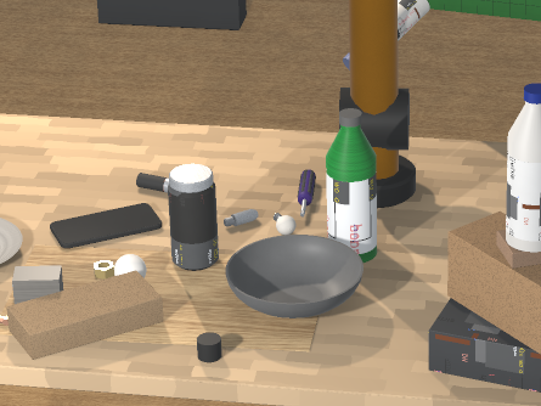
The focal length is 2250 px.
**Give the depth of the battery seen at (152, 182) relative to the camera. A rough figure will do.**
Approx. 11ft.

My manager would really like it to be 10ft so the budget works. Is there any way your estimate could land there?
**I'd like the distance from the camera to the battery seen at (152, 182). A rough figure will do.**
Approx. 11ft.

